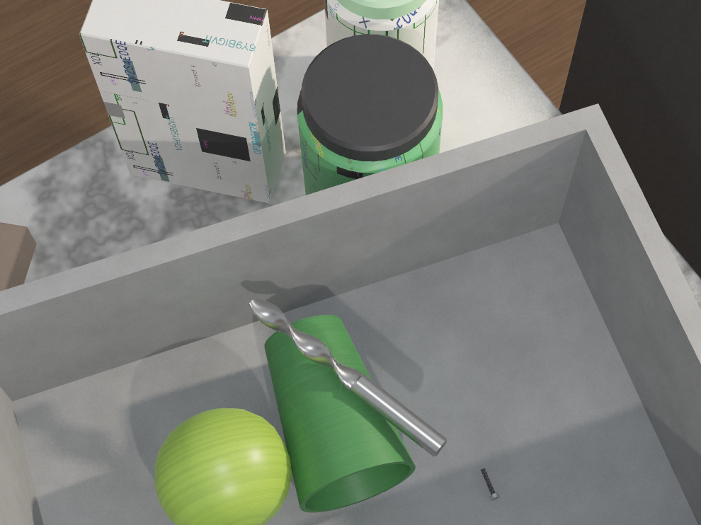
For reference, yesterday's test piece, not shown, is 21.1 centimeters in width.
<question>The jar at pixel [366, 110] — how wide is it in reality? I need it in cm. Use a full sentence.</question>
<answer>The span of the jar at pixel [366, 110] from edge to edge is 8 centimeters.</answer>
